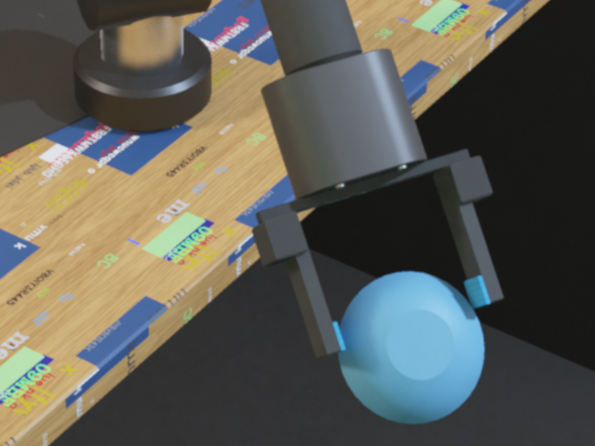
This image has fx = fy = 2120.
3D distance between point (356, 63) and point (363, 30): 54.7 centimetres
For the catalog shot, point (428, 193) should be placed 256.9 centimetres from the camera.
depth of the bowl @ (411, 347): 106.8 centimetres
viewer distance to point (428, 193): 233.7 centimetres
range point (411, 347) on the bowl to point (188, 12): 47.2 centimetres
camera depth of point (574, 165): 219.8 centimetres
